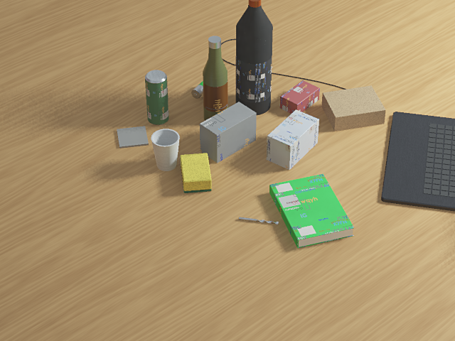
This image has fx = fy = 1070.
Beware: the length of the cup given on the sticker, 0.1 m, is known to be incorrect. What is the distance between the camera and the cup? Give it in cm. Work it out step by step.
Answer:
True size: about 9.8 cm
Edges: (165, 128), (165, 170)
Size in pixels = 170 - 128 = 42 px
Distance = focal length * true size / size in pixels = 1070 * 9.8 / 42 = 249.7 cm
